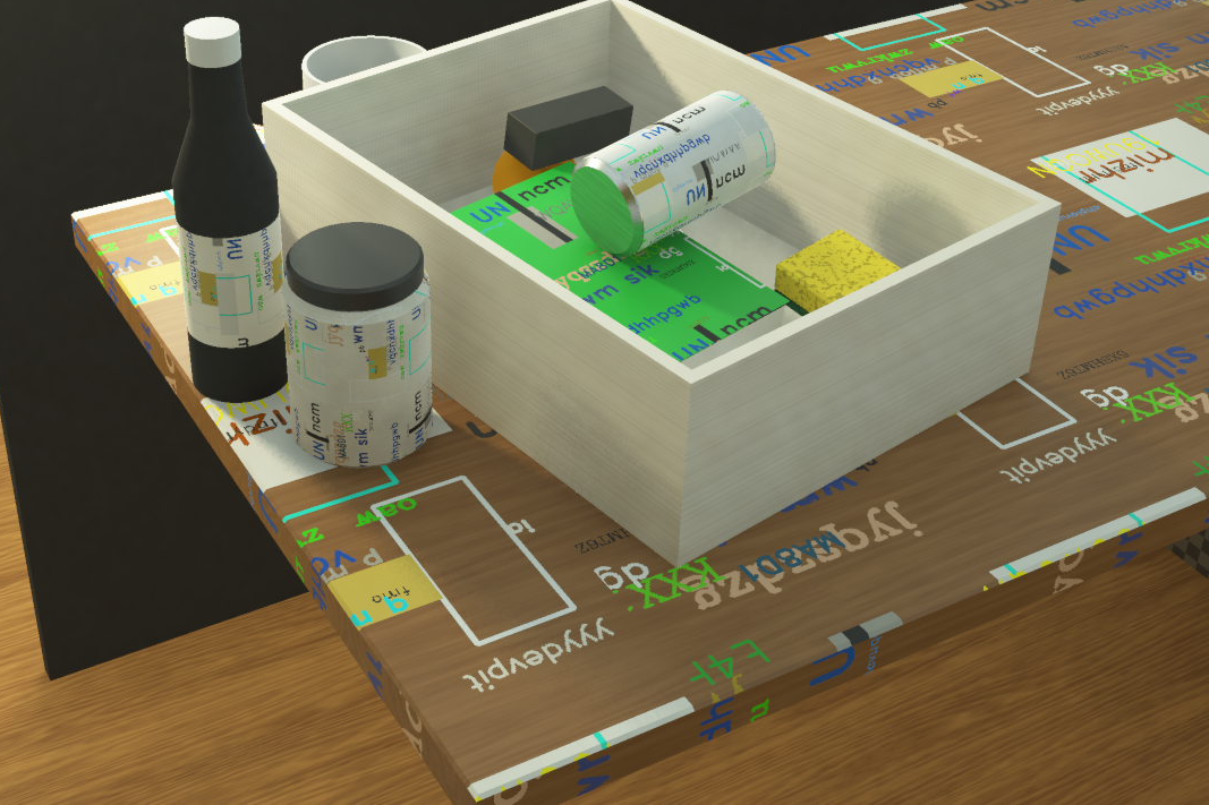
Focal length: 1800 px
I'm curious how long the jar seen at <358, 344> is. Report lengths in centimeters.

13.9 cm

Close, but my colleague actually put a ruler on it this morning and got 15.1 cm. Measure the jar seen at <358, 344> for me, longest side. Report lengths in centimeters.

15.1 cm

